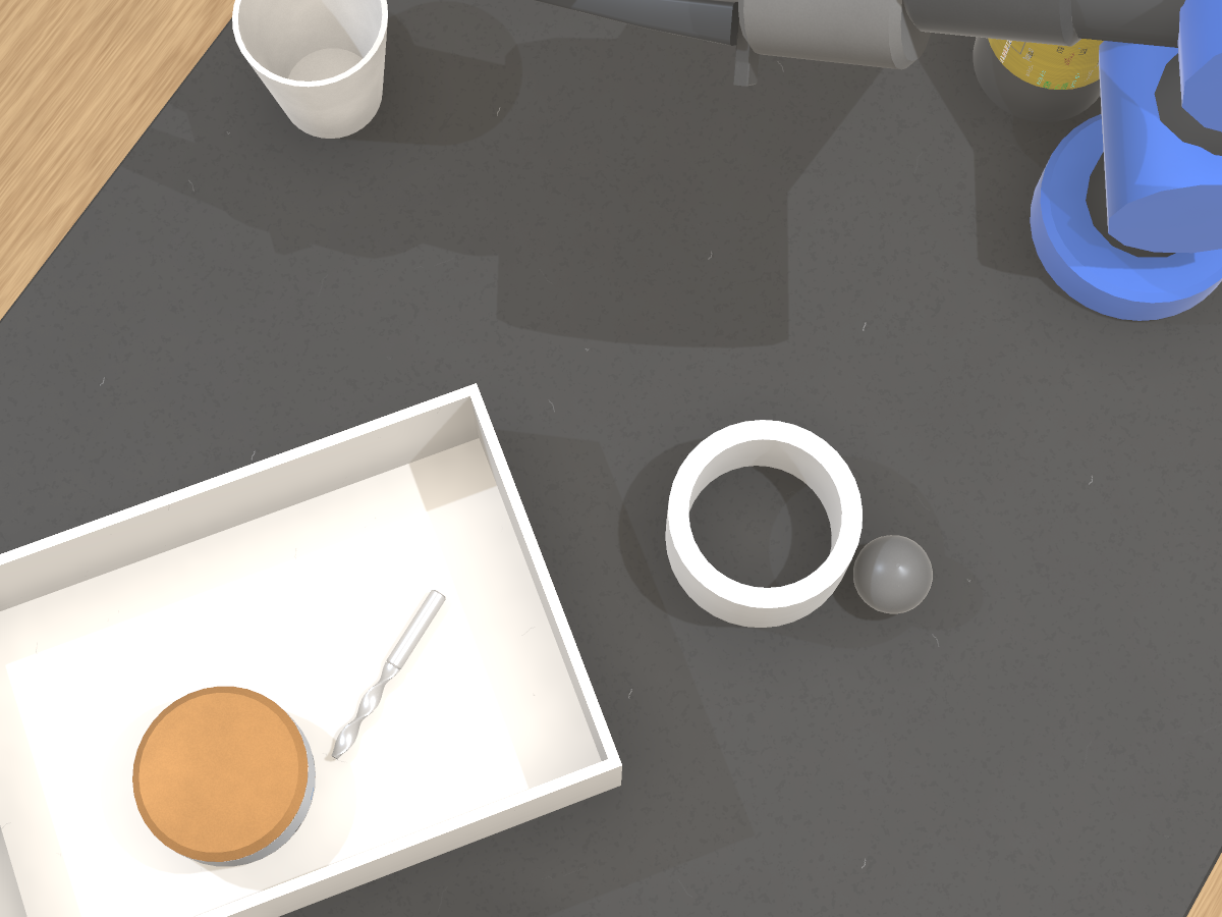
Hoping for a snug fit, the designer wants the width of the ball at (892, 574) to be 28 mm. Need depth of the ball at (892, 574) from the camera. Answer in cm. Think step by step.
Physical size ≈ 3.9 cm
Edges: (865, 601), (920, 547)
Size in the image = √((920 − 865)² + (601 − 547)²) = 77 px
Focal length ≈ 2040 px
Distance = focal length × physical size / size in the image = 2040 × 3.9 / 77 = 103.3 cm
